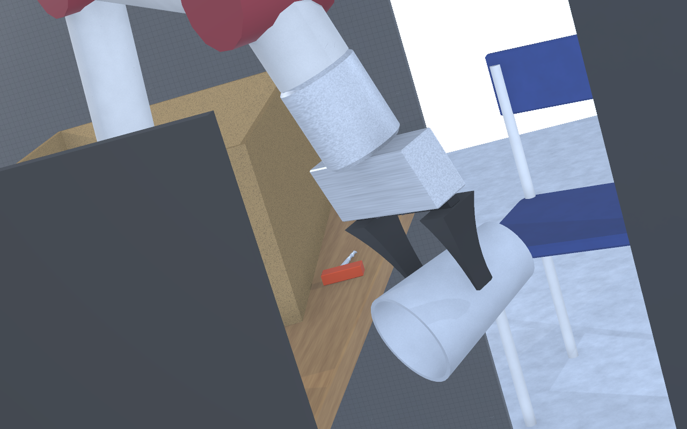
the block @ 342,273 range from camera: 159.9 cm
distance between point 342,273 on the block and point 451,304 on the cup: 72.8 cm
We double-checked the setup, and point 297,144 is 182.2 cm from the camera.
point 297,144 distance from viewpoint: 182.2 cm
